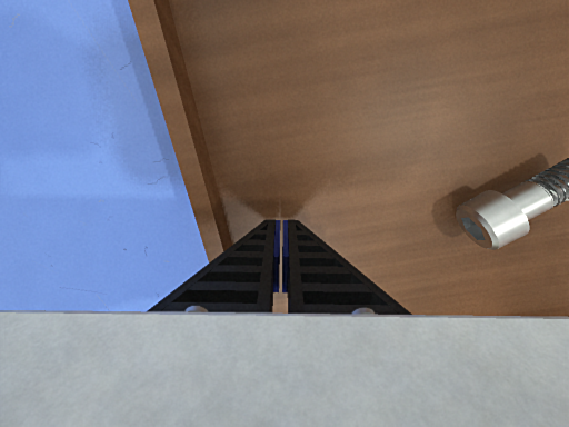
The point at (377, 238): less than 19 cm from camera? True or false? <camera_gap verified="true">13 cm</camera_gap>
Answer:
true
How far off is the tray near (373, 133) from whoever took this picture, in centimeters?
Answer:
11 cm
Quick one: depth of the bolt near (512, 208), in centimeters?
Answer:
10 cm
